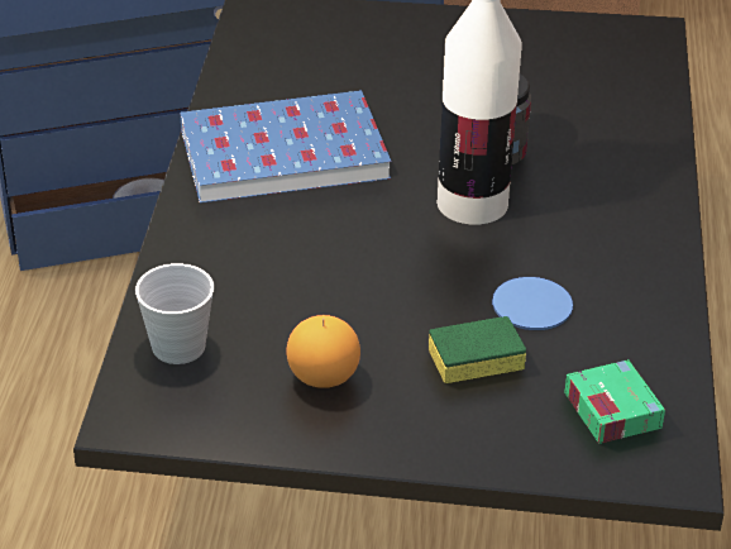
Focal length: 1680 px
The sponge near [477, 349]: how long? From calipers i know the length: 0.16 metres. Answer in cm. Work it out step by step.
Physical size = 16.0 cm (your figure)
Answer: 16.0 cm
